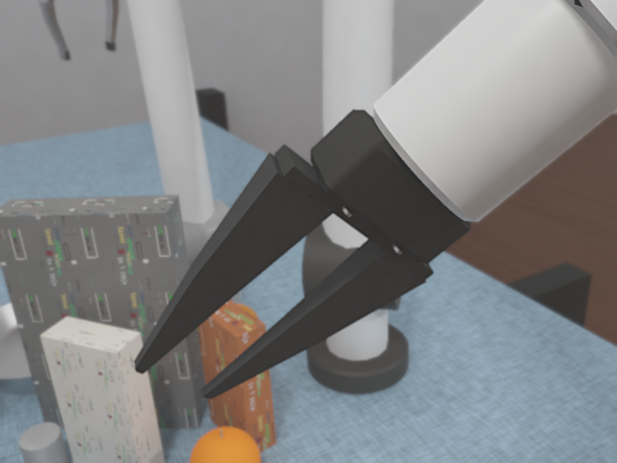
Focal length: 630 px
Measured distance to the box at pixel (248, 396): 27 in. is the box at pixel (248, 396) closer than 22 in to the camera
no

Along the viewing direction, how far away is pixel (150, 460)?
approximately 27 in

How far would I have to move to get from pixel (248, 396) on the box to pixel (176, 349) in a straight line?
approximately 4 in

